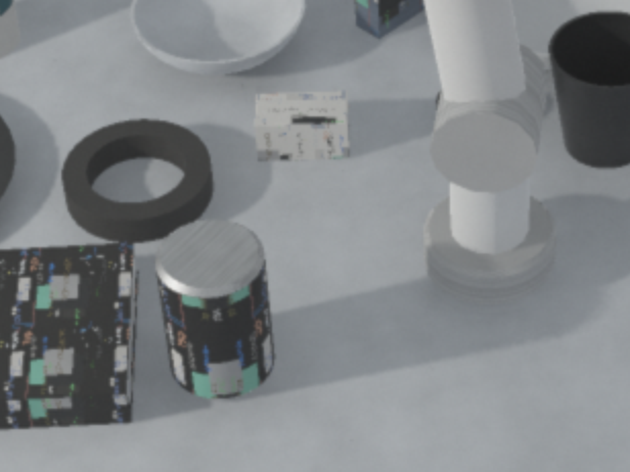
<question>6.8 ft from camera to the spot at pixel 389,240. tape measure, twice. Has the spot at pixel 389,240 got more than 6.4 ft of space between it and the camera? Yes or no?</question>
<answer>Yes.</answer>
